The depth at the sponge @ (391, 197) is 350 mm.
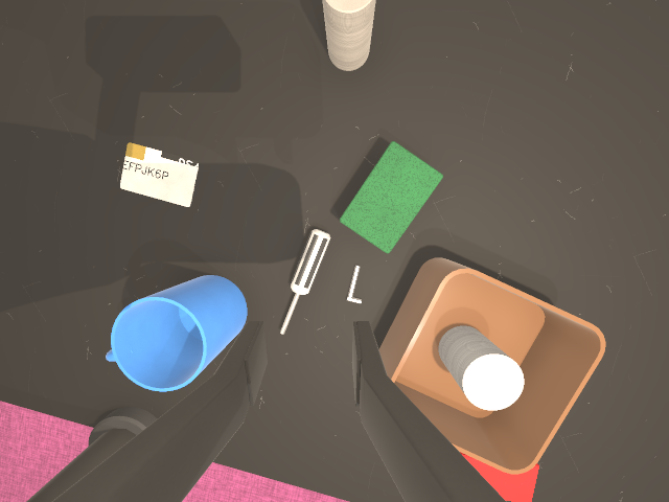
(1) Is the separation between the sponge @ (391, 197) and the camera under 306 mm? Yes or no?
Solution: No
